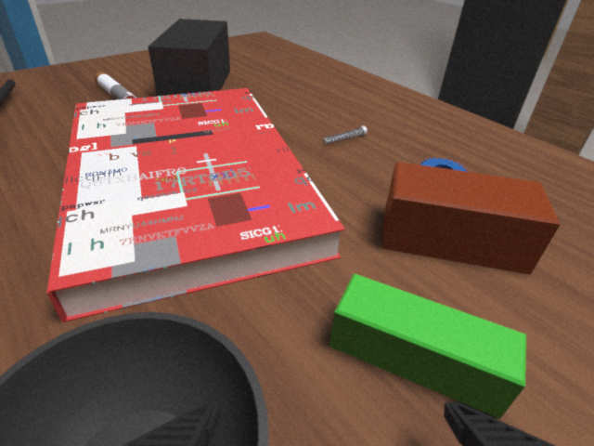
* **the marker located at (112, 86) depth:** 39 cm.
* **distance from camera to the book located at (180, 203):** 23.2 cm.
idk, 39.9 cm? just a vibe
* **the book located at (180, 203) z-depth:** 23.2 cm.
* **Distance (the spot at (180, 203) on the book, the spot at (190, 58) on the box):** 19.2 cm.
